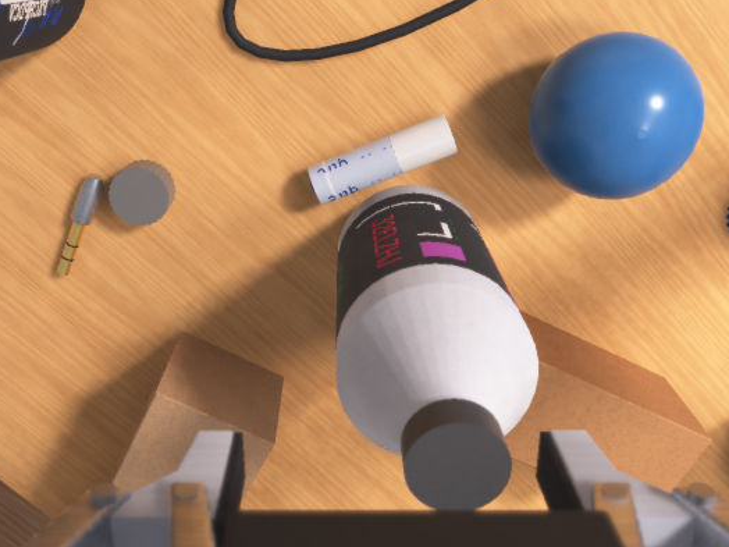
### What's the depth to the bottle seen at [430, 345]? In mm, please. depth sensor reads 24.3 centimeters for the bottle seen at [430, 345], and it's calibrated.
243mm.

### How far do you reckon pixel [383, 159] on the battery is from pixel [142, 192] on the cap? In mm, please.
About 109mm.

